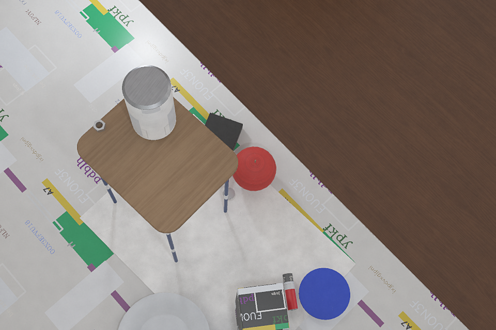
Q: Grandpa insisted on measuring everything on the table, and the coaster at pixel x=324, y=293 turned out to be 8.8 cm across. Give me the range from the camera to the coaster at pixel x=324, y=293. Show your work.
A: Actual size ≈ 8.8 cm (given)
Edges: (298, 293), (350, 293)
Apparent size = 350 − 298 = 52 px
Focal length ≈ 680 px
Depth = focal length × actual size ÷ apparent size = 680 × 8.8 ÷ 52 = 115.1 cm
